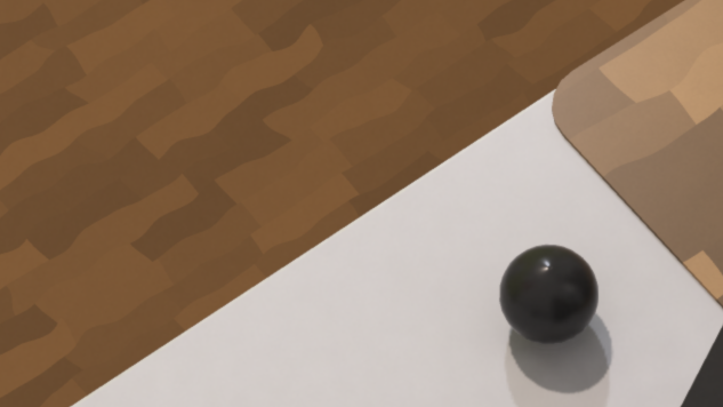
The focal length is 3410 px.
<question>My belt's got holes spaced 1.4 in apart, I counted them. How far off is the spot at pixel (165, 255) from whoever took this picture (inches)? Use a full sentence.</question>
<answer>The range from the camera to the spot at pixel (165, 255) is 75.6 in.</answer>
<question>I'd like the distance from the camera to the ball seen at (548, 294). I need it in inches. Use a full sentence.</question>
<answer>In camera coordinates, the ball seen at (548, 294) has a depth of 39.6 in.</answer>
